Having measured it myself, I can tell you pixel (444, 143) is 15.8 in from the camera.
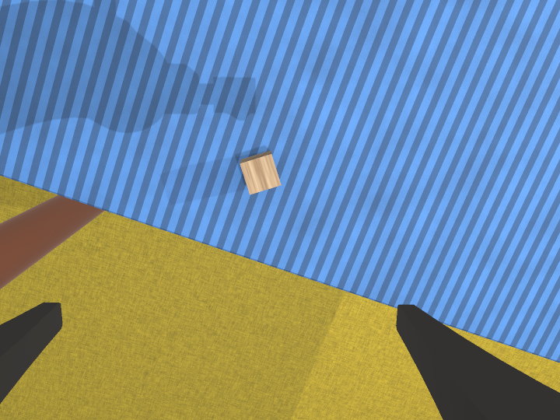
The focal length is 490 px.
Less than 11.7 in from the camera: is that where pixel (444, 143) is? Nope
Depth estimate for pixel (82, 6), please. The depth is 14.3 in.
